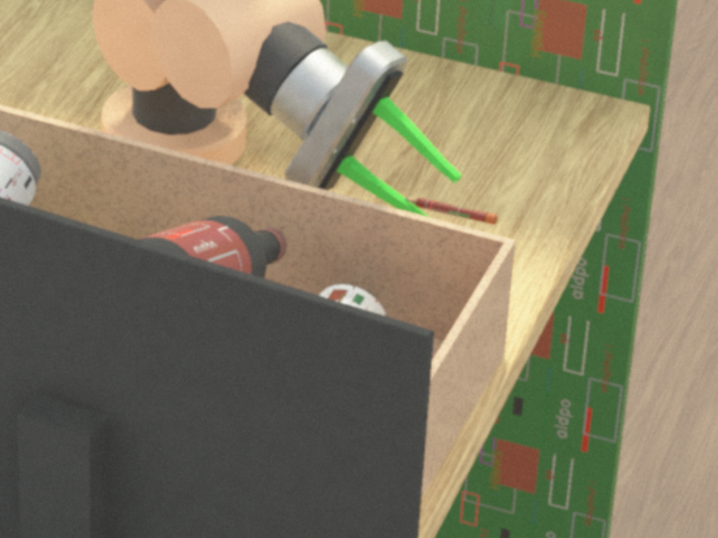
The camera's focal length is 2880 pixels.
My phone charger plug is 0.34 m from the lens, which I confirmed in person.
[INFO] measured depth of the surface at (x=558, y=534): 3.1 m
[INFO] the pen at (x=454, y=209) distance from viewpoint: 2.4 m
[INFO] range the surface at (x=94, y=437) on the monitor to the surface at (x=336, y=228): 0.6 m
